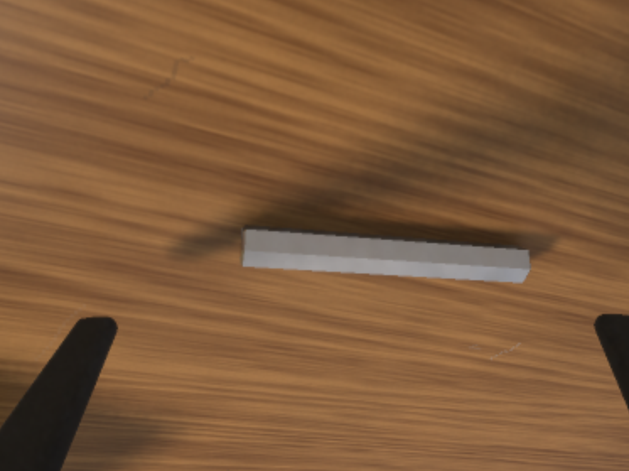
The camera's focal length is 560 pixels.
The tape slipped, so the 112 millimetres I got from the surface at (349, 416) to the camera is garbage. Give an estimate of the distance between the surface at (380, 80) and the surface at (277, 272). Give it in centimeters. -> roughly 4.6 cm
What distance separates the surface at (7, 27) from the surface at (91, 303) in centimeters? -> Straight line: 5.7 cm.
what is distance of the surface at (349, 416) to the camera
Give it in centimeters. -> 15.7 cm.
